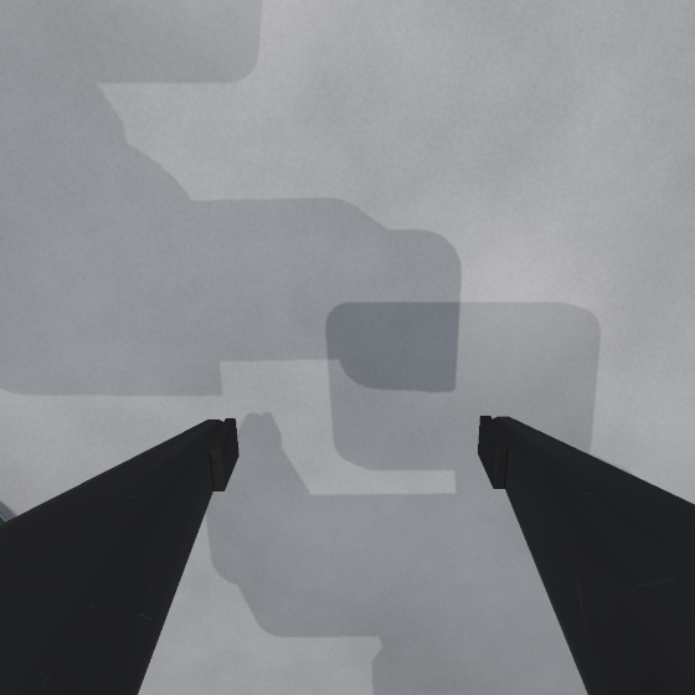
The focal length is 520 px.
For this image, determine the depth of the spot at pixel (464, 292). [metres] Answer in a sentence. The distance between the lens and the spot at pixel (464, 292) is 0.132 metres.
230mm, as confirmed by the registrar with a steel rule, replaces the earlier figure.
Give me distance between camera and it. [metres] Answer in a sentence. Along the camera's viewing axis, the spot at pixel (464, 292) is 0.23 metres out.
